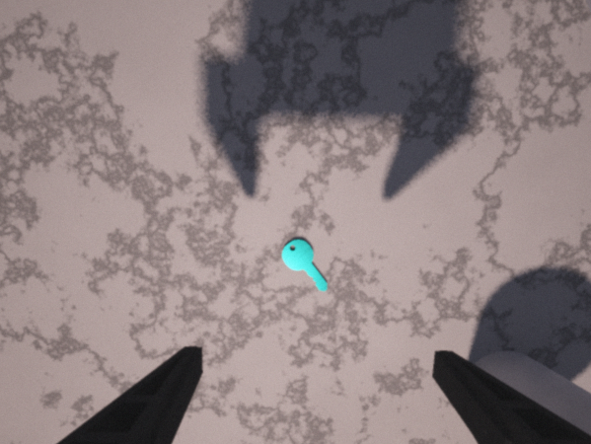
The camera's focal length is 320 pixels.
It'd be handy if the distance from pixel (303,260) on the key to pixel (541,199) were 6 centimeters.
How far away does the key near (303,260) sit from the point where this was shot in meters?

0.202

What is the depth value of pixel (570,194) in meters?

0.204

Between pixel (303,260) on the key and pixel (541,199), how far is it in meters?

0.155

